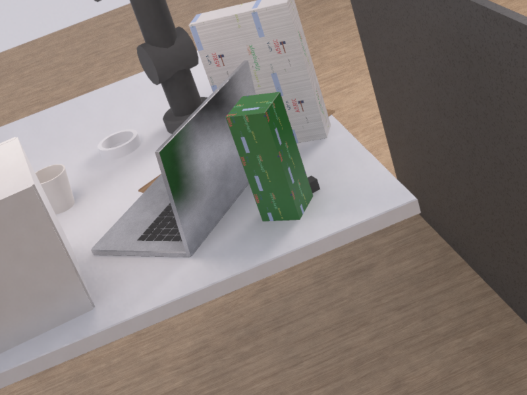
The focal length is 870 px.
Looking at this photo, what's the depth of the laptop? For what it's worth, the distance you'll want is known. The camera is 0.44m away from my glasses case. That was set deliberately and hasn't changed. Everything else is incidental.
~1.45m
